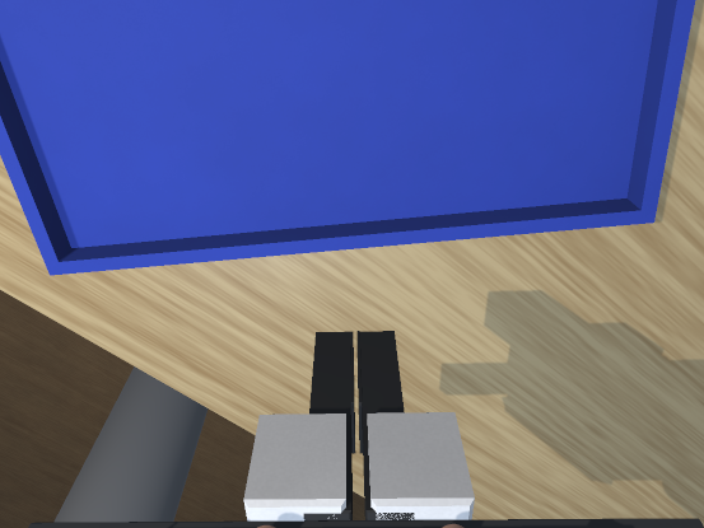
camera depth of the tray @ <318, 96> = 24 centimeters
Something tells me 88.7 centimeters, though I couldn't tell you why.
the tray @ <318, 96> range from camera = 24 centimeters
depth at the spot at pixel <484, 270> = 28.7 centimeters
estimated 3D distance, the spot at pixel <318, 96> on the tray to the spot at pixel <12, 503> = 147.8 centimeters
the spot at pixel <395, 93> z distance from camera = 24 centimeters
